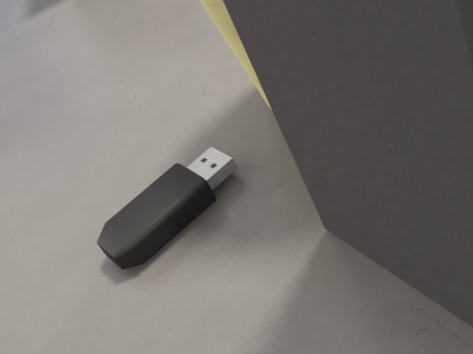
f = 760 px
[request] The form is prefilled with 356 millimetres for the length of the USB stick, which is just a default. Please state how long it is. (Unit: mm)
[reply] 49 millimetres
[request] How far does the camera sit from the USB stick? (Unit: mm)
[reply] 227 millimetres
